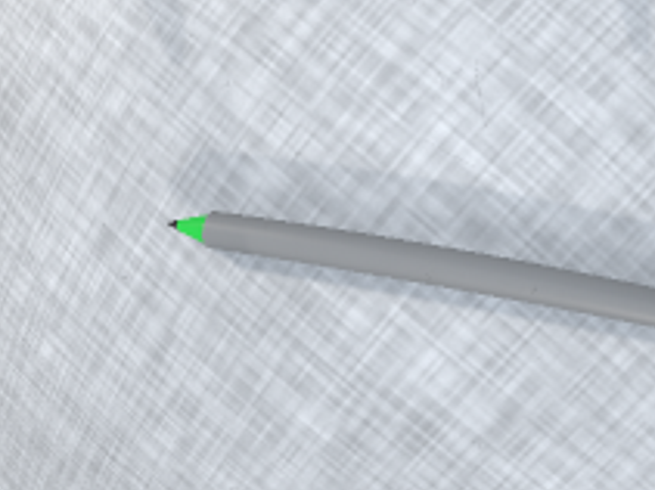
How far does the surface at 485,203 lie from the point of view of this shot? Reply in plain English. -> About 13.2 centimeters from the camera.
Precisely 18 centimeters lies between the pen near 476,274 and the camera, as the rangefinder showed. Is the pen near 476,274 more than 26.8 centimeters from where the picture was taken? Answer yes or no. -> No.
